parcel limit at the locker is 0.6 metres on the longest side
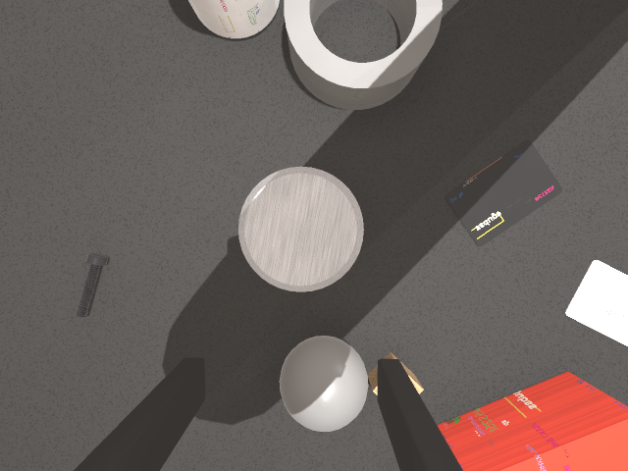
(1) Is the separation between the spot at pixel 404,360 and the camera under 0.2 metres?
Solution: No
